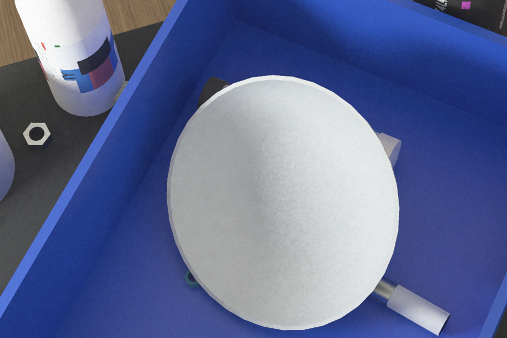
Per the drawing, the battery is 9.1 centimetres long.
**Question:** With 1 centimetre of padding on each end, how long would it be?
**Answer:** 11.1 centimetres.

